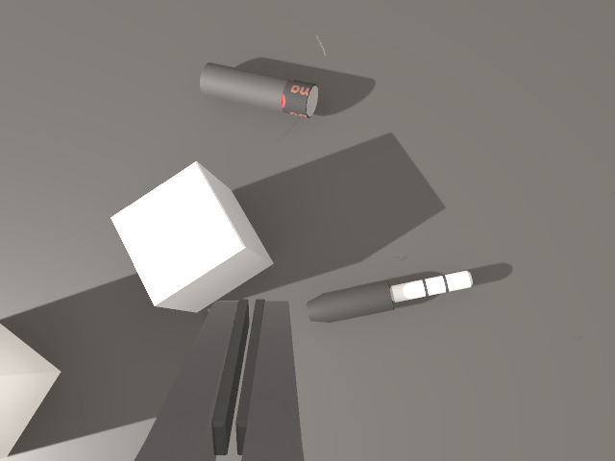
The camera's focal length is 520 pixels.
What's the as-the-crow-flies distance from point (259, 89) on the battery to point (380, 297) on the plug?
9.9 centimetres.
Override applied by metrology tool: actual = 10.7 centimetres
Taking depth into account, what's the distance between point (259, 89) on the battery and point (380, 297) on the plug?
10.7 centimetres.
